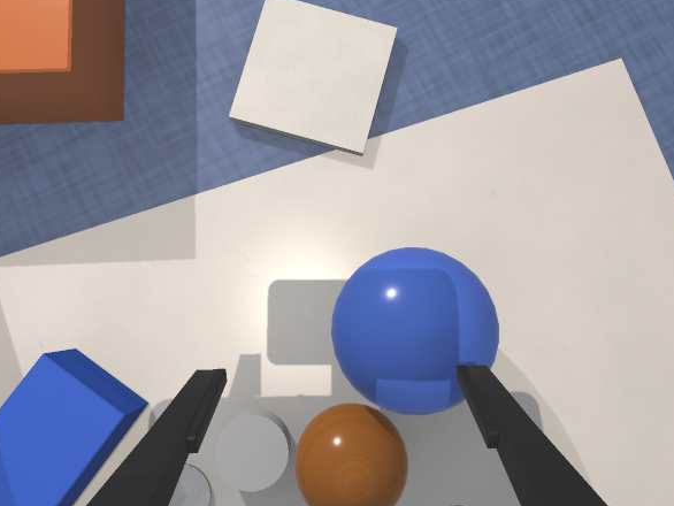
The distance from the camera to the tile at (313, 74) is 0.2 m.
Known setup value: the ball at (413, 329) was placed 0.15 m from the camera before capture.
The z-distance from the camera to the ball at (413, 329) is 0.15 m.
